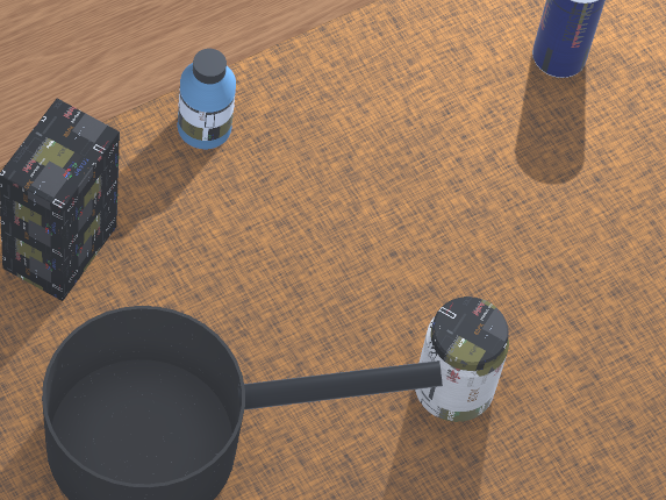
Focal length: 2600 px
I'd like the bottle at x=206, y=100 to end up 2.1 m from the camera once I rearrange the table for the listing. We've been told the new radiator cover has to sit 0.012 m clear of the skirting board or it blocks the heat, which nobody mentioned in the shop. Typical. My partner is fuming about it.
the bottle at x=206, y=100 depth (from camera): 2.4 m
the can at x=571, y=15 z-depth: 2.4 m
